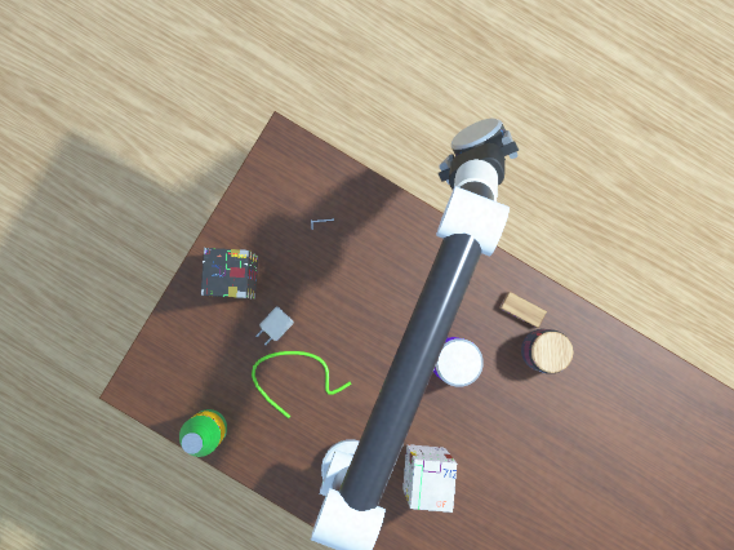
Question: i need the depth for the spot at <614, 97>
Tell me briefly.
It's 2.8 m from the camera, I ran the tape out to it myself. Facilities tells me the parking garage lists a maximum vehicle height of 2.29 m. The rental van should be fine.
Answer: Depth: 2.8 m.

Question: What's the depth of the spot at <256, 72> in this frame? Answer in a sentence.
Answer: The camera is 2.78 m from the spot at <256, 72>.

